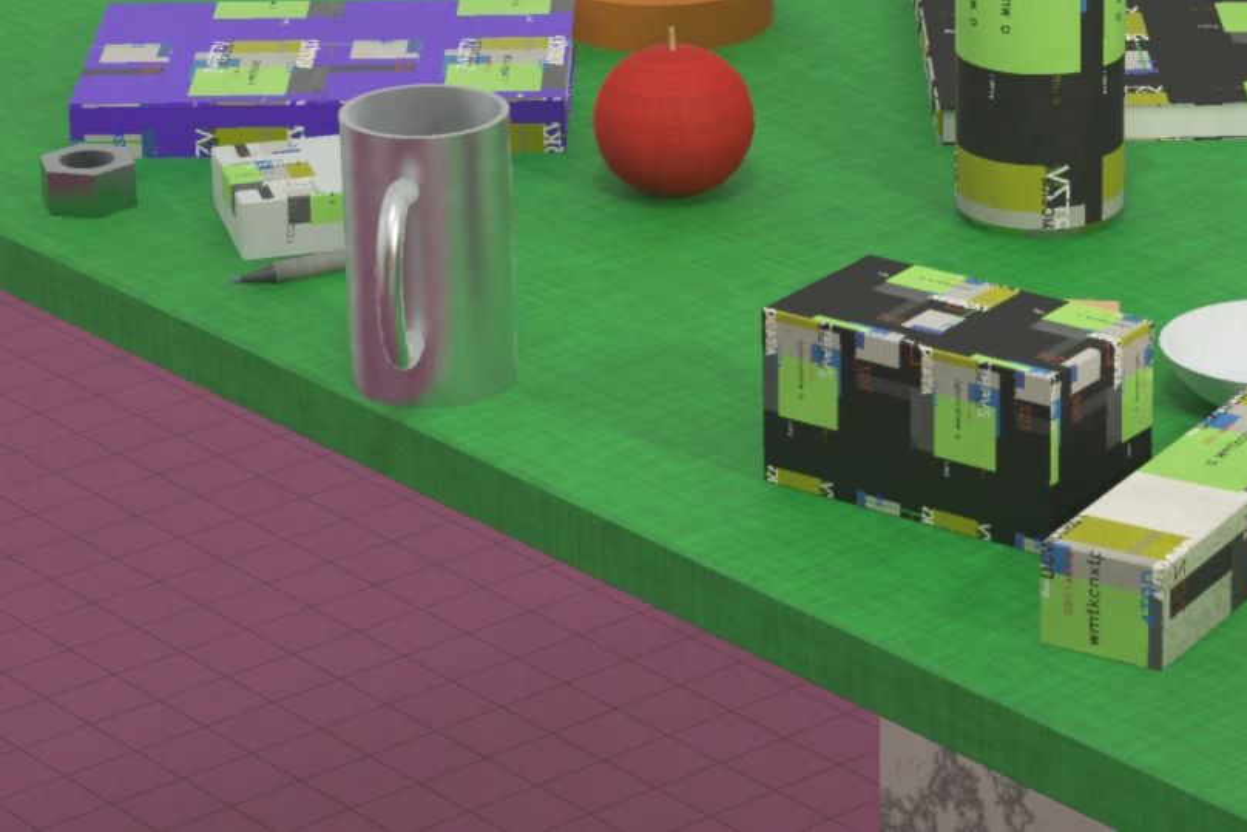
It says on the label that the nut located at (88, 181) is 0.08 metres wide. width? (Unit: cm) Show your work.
Real size ≈ 8.0 cm (from the question)
So the width is 8.0 cm.
